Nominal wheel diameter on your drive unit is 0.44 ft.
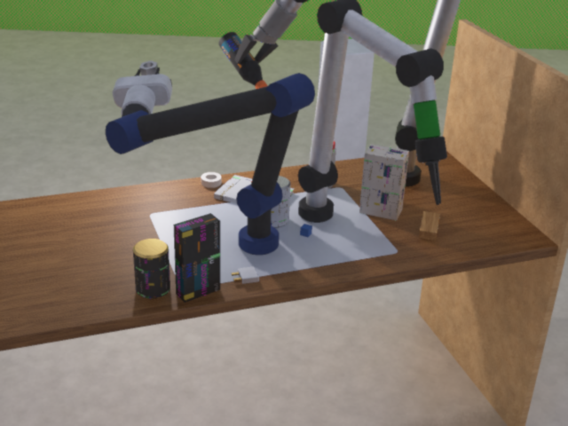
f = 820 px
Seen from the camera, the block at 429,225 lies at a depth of 7 ft.
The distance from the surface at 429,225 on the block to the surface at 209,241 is 2 ft.
